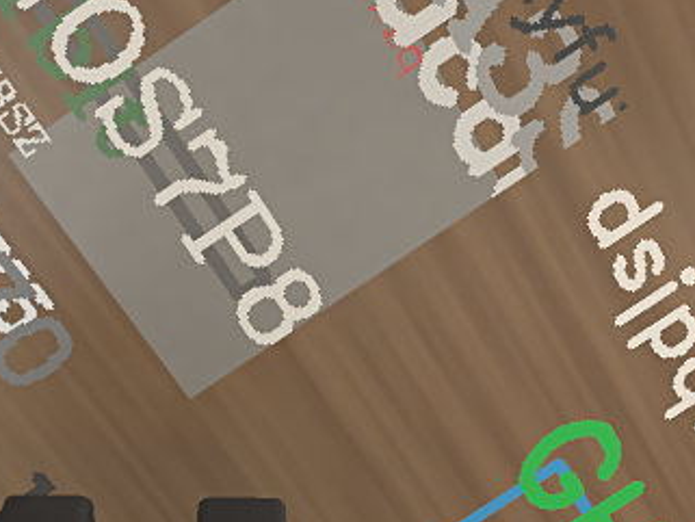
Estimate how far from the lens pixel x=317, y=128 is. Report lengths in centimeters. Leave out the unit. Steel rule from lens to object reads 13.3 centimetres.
13.3

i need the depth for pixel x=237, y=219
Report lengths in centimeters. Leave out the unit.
13.2

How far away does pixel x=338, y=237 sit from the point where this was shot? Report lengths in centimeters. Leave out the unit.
13.8

